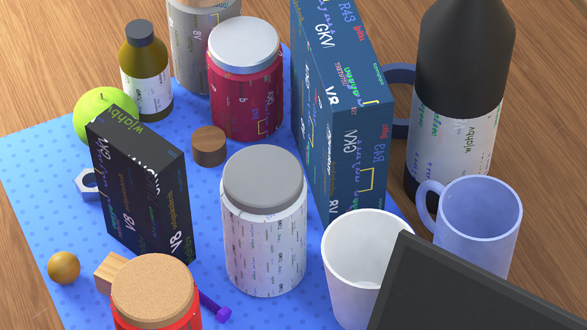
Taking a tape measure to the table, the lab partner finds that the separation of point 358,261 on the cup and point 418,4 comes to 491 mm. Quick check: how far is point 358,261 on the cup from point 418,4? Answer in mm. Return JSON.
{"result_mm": 491}
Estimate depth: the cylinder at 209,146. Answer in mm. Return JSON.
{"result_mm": 1501}
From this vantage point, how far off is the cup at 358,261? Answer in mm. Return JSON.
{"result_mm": 1379}
